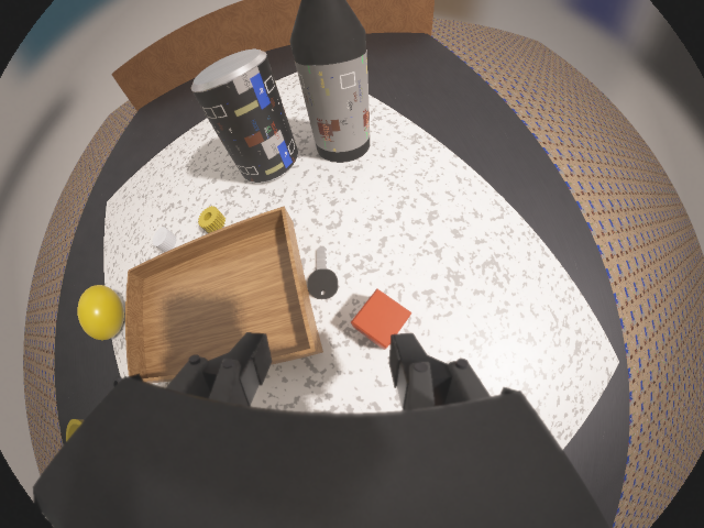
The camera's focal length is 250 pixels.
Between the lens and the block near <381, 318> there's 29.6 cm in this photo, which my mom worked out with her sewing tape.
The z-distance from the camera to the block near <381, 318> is 29.6 cm.
